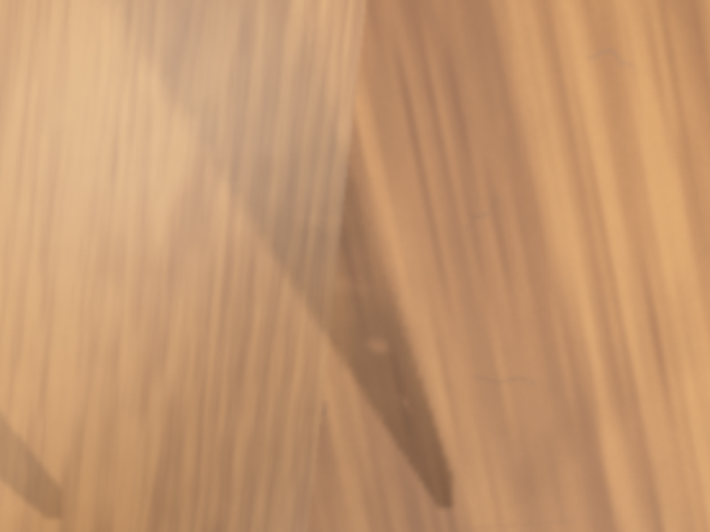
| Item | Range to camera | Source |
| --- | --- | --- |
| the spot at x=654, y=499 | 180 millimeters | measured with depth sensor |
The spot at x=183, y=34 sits 163 millimeters from the camera.
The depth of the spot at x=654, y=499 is 180 millimeters.
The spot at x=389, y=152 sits 170 millimeters from the camera.
